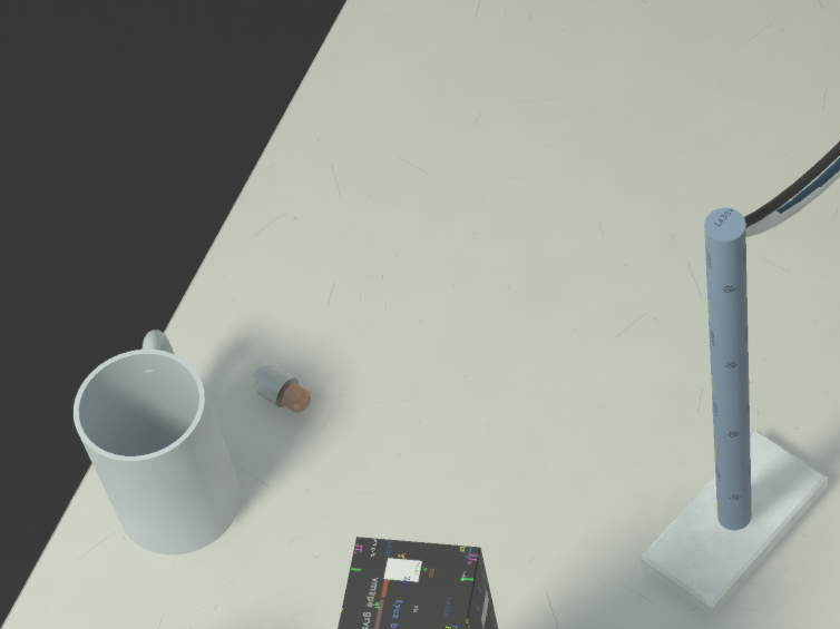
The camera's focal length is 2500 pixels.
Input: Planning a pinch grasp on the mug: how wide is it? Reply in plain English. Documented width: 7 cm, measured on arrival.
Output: From what you told me, 7 cm.
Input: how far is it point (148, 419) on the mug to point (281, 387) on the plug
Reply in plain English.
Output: I get 8 cm.
